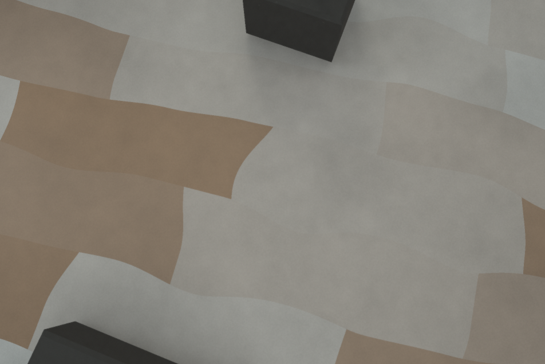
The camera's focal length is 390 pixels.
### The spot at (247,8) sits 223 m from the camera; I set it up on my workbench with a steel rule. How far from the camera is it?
223 m can't be right. It looks like about 223 mm.

